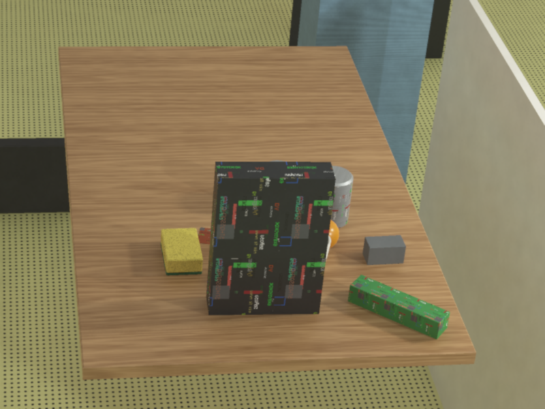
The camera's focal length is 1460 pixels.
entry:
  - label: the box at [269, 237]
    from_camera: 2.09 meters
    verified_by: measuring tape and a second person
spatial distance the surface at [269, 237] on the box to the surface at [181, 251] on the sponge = 0.2 meters
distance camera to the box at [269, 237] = 2.09 meters
